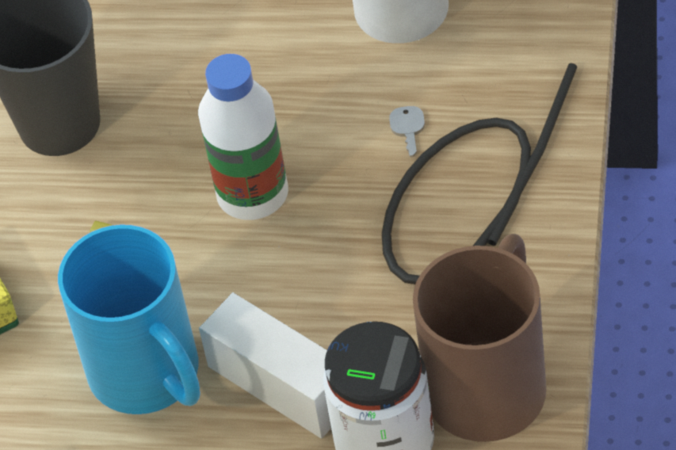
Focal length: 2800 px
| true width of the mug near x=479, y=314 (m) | 0.08 |
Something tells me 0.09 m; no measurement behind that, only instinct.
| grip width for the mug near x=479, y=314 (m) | 0.08 |
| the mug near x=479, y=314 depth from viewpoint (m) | 1.81 |
